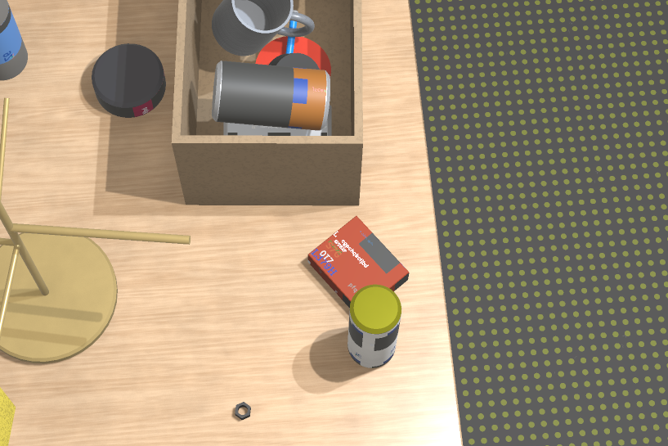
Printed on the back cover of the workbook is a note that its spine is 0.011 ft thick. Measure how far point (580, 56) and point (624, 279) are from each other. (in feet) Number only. 1.4
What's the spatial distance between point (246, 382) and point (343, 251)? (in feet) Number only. 0.6
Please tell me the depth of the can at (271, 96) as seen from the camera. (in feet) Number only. 4.9
